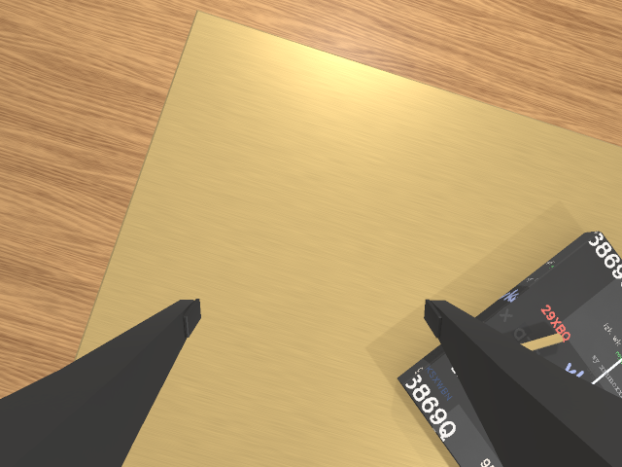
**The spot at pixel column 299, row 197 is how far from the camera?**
Approximately 10.7 inches.

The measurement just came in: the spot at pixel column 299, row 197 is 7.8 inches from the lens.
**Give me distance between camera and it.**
7.8 inches.

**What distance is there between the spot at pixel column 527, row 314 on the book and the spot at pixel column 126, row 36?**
Approximately 40.5 inches.

